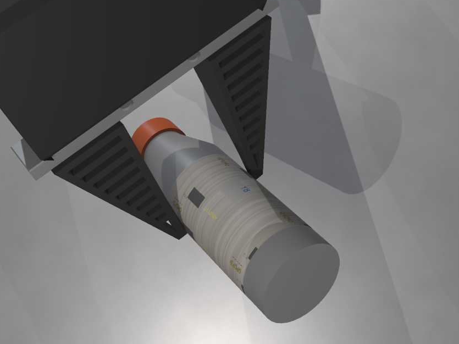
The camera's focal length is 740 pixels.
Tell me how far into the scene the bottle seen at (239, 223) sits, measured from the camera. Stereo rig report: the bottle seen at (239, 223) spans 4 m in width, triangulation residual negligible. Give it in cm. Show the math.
4 m can't be right, so I'll go by the picture.
Physical span ≈ 4.2 cm
Opposite edges: (198, 245), (260, 183)
Span in the image = √((260 - 198)² + (245 - 183)²) = 88 px
Depth = focal length × physical span / span in the image = 740 × 4.2 / 88 = 35.3 cm
